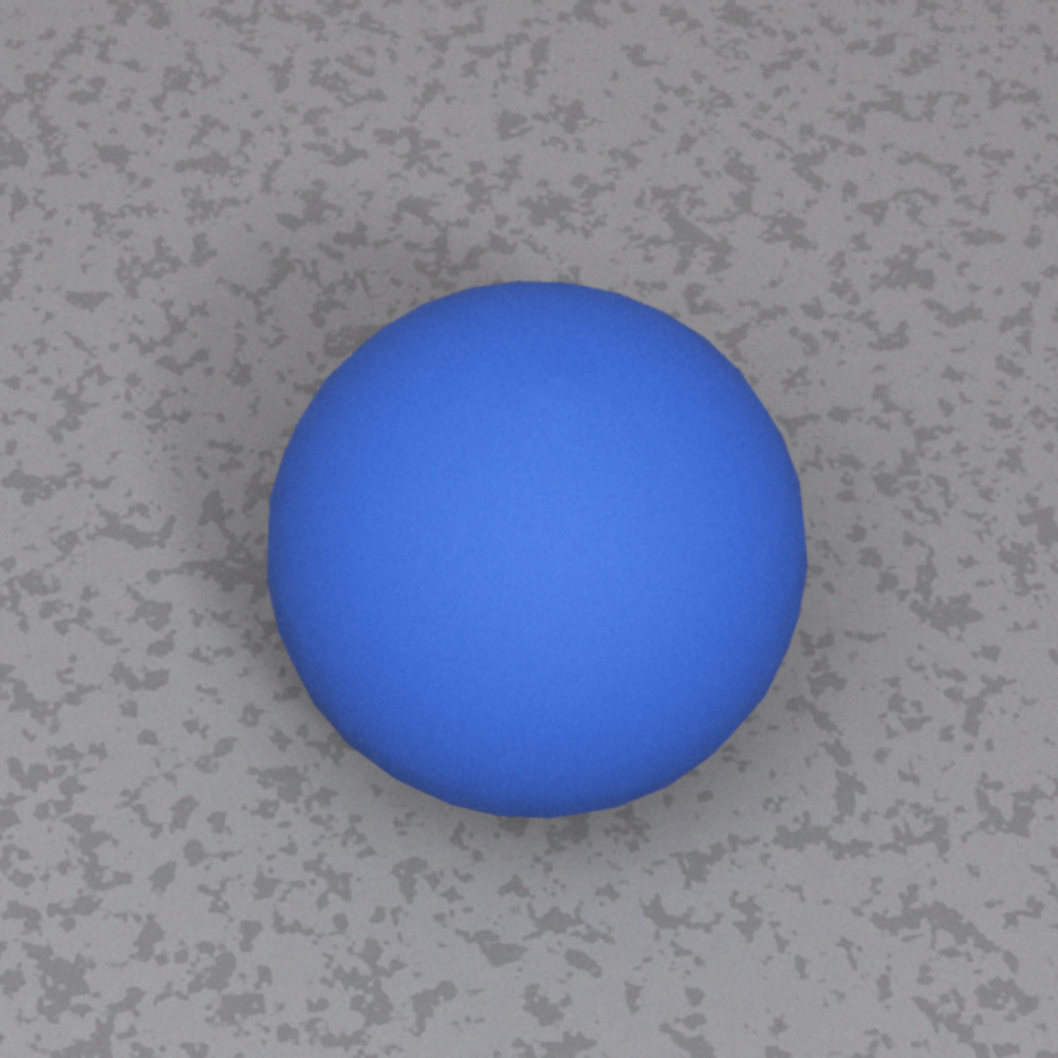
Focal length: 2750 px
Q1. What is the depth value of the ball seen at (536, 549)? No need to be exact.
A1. 0.26 metres

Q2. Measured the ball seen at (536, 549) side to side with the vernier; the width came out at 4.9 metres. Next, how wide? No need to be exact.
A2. It looks closer to 0.05 metres, so I'd double-check that 4.9 metres.

